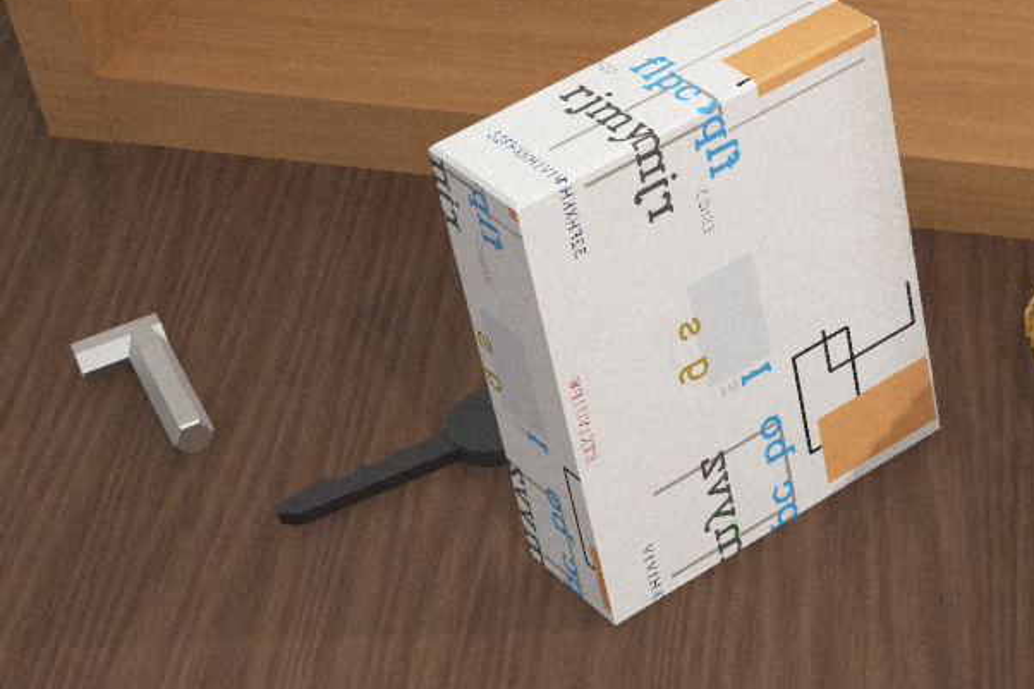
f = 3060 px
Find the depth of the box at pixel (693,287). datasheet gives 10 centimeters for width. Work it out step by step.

Real size ≈ 10.0 cm, as given
Endpoints: (480, 353), (911, 243)
Size in the image = √((911 - 480)² + (353 - 243)²) = 445 px
Depth = focal length · real size / size in the image = 3060 · 10.0 / 445 = 68.8 cm
